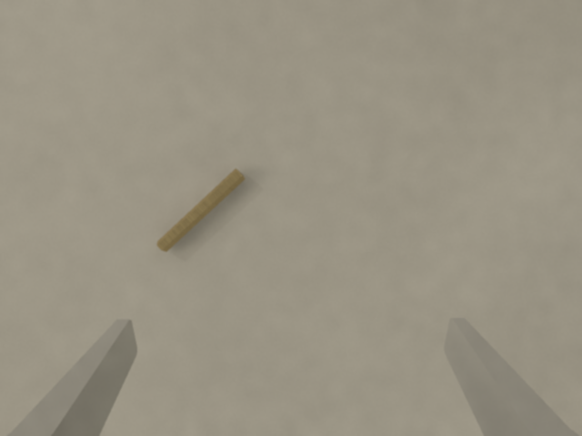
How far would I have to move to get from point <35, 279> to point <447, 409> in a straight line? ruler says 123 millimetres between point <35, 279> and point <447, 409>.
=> 123 millimetres
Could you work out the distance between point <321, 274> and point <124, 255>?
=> roughly 56 millimetres
